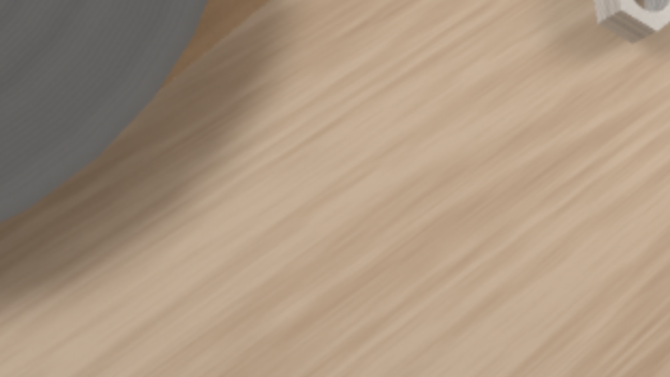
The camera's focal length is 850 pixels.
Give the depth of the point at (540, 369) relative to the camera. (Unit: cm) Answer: 19.6 cm
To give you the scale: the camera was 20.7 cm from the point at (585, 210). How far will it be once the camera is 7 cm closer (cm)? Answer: 13.7 cm
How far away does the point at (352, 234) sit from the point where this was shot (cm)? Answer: 18.9 cm
